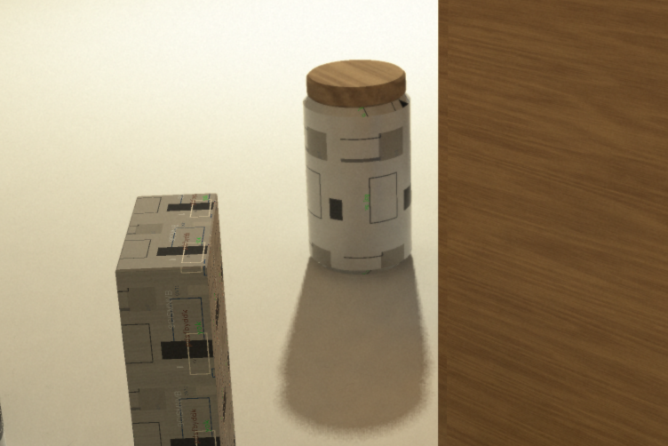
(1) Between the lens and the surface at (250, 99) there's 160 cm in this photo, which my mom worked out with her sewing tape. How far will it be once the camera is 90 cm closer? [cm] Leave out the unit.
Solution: 70
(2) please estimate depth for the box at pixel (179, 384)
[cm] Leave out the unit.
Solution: 70.1
